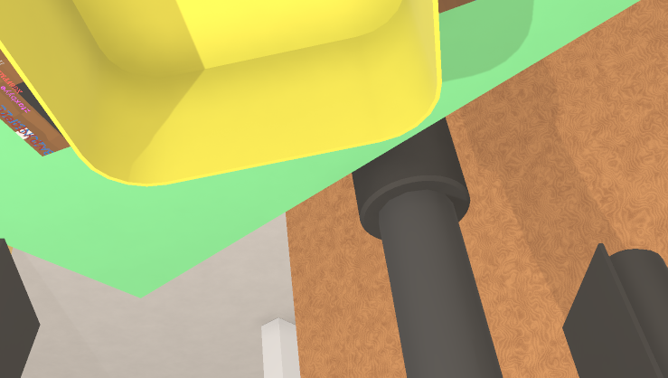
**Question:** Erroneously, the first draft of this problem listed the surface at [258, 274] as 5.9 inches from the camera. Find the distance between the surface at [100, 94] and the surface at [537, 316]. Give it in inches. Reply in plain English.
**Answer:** Approximately 17.8 inches.

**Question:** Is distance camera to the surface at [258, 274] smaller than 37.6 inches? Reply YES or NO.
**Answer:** NO

